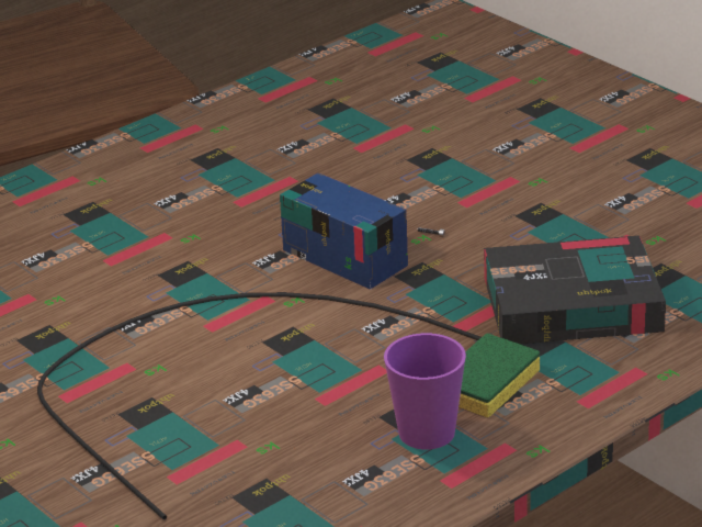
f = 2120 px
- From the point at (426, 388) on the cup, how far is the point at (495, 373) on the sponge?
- 14 centimeters
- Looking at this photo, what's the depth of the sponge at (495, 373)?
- 219 centimeters
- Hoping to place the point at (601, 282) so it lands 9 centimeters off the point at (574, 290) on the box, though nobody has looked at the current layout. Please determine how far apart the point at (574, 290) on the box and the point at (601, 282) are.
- 3 centimeters
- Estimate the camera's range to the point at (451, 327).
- 230 centimeters
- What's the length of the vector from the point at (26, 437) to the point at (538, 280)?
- 57 centimeters
